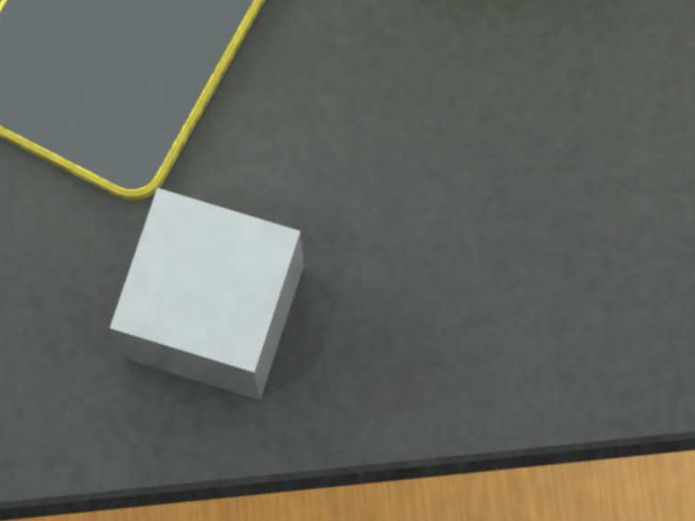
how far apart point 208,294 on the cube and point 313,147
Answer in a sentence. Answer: A string stretched from point 208,294 on the cube to point 313,147 would measure 0.084m.
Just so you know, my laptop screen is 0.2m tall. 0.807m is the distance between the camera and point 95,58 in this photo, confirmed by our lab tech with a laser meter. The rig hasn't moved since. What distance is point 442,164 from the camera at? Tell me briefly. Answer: Measured from the camera, point 442,164 is 0.806m away.
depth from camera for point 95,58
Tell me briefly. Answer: The distance from the camera to point 95,58 is 0.807m.
